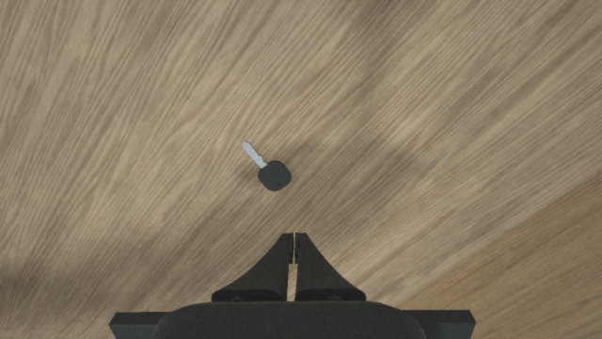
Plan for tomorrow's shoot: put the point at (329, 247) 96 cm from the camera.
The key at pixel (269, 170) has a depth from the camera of 24.4 cm.
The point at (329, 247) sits 28.7 cm from the camera.
